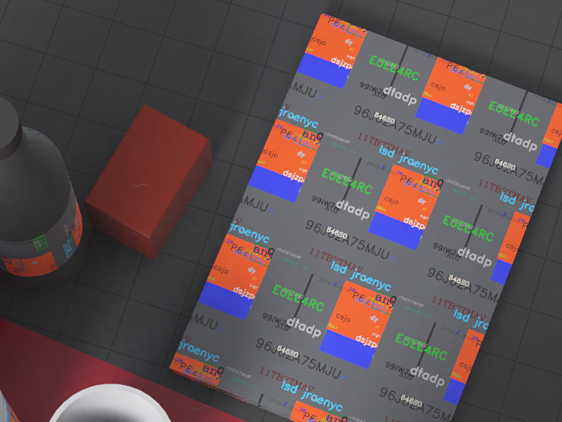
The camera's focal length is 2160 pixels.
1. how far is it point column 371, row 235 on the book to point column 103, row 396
About 199 mm.
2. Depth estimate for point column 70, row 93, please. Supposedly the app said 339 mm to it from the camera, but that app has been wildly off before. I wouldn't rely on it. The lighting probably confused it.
About 1331 mm.
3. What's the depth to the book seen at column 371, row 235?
About 1295 mm.
